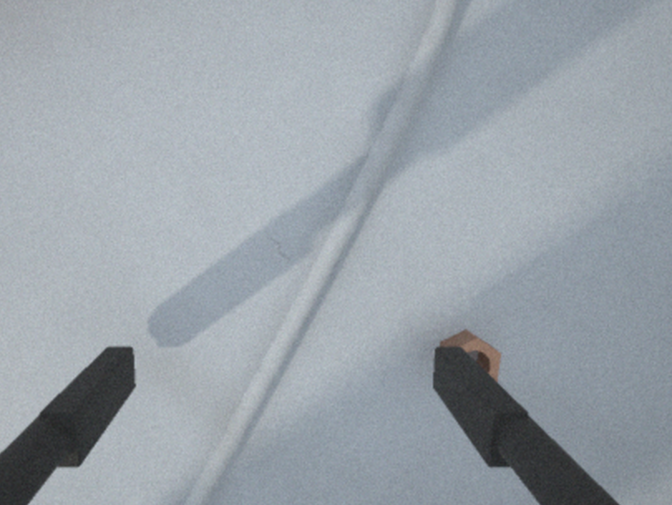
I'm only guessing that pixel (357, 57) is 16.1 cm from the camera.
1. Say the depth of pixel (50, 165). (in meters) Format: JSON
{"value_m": 0.125}
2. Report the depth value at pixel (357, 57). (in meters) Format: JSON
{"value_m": 0.133}
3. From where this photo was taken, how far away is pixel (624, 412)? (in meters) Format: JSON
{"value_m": 0.166}
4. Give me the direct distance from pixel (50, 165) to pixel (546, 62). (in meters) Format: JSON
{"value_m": 0.148}
